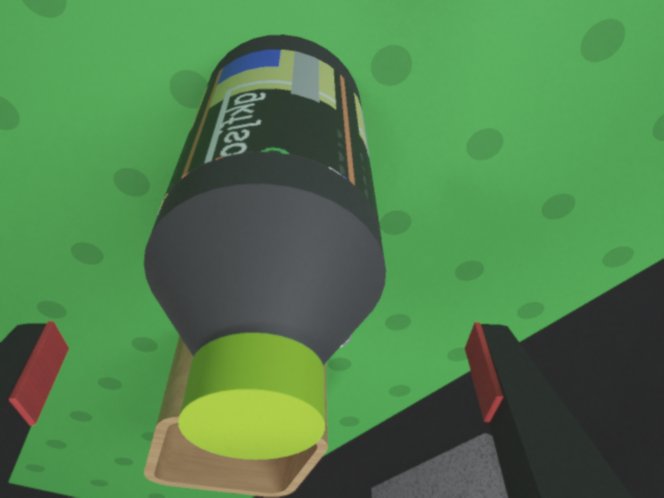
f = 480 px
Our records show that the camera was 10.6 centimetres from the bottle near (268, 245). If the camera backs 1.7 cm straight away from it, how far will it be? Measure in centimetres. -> 12.3 cm
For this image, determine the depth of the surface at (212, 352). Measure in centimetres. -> 9.9 cm
